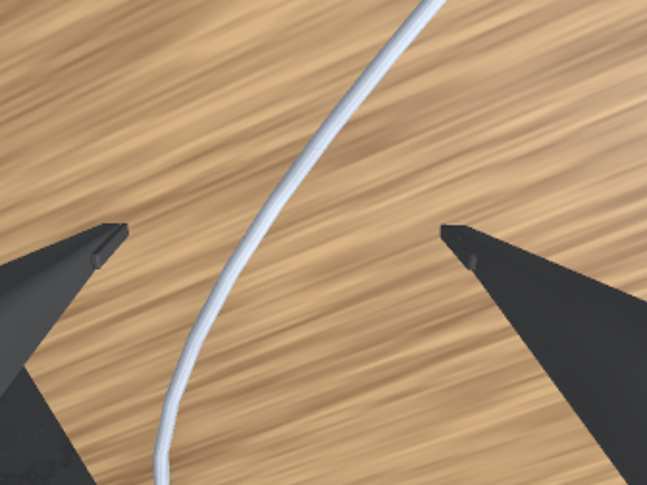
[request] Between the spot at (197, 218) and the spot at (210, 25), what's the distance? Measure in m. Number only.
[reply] 0.067
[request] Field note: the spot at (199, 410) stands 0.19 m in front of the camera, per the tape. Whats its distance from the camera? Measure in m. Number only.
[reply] 0.19
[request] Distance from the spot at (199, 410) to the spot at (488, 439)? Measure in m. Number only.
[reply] 0.113
